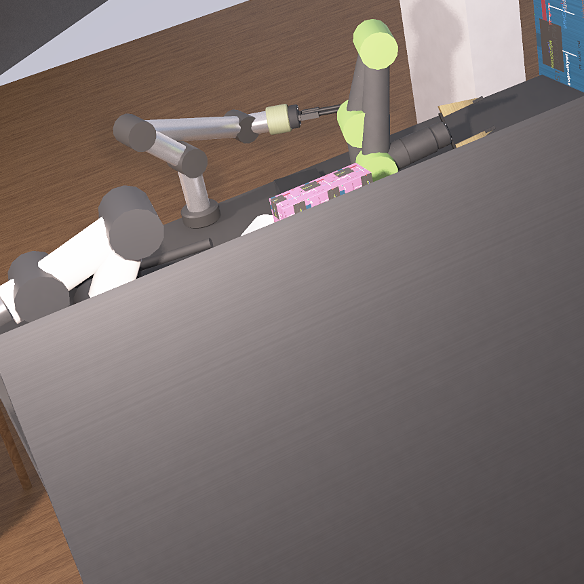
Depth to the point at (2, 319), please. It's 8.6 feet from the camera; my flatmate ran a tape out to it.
8.6 feet
